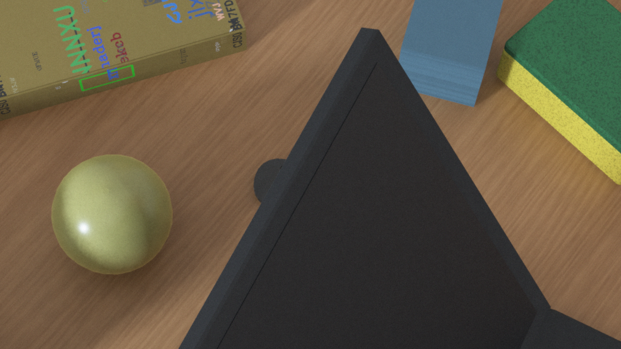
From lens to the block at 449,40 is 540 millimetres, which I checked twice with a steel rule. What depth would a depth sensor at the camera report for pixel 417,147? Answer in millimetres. 433 millimetres
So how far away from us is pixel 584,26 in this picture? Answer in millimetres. 551 millimetres
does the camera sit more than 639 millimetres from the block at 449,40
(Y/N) N
